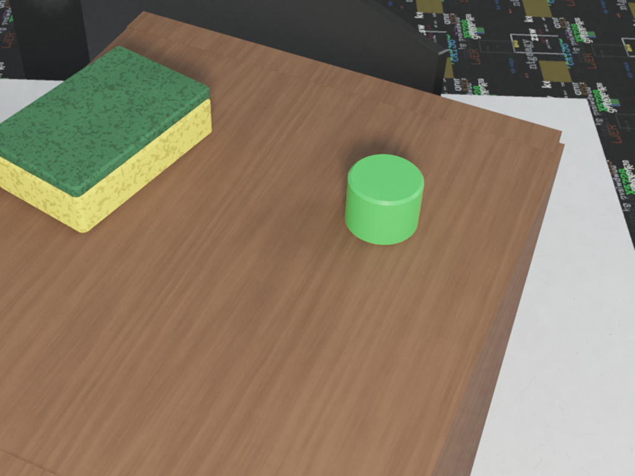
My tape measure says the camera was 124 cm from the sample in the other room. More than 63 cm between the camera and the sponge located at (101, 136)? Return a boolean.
False
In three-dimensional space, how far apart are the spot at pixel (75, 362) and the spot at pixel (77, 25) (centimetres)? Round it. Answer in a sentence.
A string stretched from the spot at pixel (75, 362) to the spot at pixel (77, 25) would measure 171 cm.
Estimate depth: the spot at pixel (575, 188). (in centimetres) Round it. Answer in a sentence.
Seen from the camera, the spot at pixel (575, 188) lies at a depth of 118 cm.
